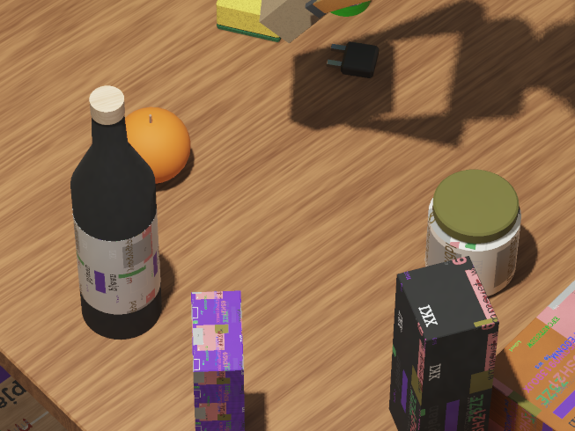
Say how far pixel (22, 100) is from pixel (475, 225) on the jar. 0.51 metres
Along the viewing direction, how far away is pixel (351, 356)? 2.58 metres
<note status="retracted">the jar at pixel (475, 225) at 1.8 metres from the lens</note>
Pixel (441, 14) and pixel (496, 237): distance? 0.38 metres
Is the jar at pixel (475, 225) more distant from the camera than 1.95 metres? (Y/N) Y
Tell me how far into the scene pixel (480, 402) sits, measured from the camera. 2.44 metres
